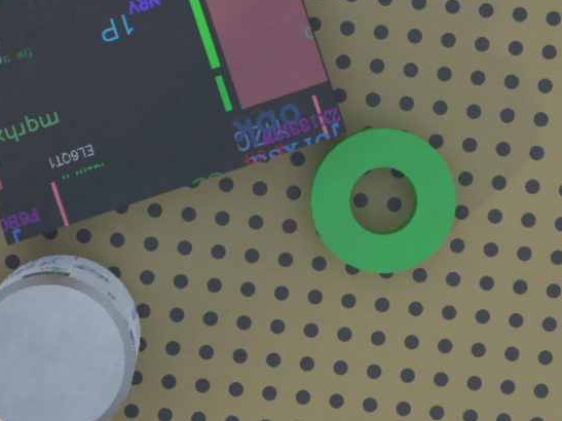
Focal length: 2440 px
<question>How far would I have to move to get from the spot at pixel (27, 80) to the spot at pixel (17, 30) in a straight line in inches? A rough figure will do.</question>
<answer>approx. 1 in</answer>
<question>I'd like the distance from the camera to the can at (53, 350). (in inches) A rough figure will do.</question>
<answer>approx. 41 in</answer>
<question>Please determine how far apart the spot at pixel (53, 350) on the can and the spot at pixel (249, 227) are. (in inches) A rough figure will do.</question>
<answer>approx. 6 in</answer>
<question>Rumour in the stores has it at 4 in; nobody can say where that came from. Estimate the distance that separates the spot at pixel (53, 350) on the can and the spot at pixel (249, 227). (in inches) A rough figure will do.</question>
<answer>approx. 6 in</answer>
